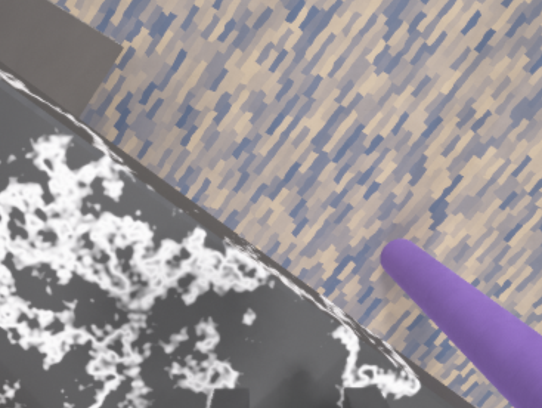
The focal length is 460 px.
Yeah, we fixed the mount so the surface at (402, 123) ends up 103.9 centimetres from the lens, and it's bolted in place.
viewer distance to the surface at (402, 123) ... 103.9 centimetres
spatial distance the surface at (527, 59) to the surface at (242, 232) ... 70.1 centimetres
